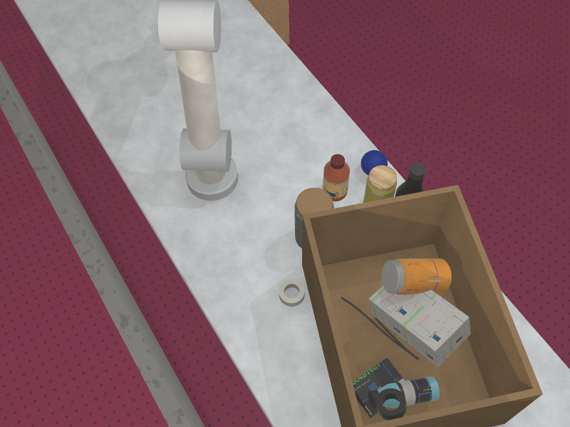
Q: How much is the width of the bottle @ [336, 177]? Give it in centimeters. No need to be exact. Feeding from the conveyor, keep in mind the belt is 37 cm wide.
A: 5 cm
